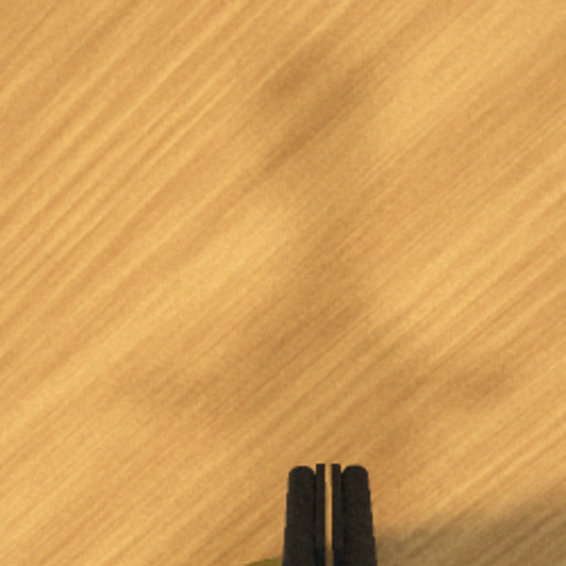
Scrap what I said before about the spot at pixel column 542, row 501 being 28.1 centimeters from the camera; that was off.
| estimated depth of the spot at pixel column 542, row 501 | 28.7 centimeters |
